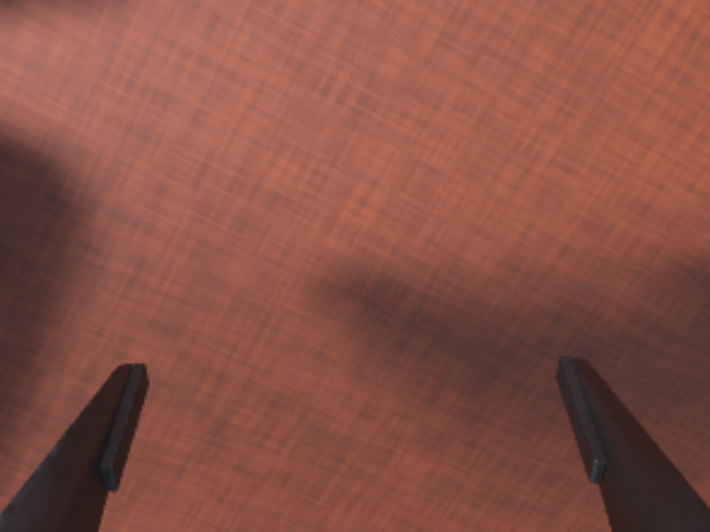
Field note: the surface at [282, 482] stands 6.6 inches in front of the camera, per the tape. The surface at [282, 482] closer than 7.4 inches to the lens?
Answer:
Yes
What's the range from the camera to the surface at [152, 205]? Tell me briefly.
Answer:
That's 5.4 inches.
